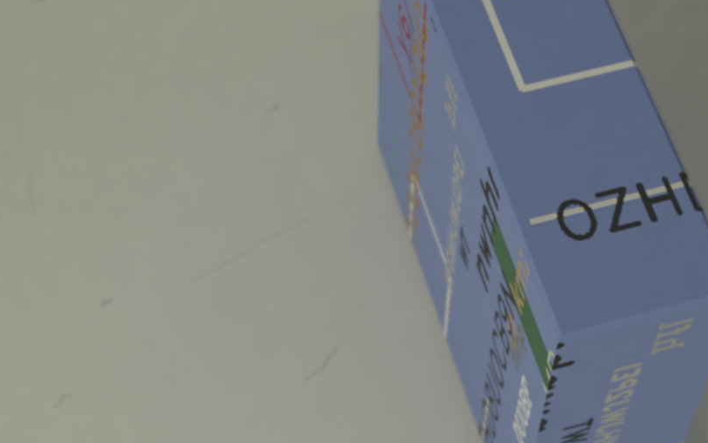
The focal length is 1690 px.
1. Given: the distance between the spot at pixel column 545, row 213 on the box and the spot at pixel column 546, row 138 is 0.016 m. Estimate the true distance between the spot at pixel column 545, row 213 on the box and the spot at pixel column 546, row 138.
0.016 m
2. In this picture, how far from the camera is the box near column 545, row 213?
~0.298 m
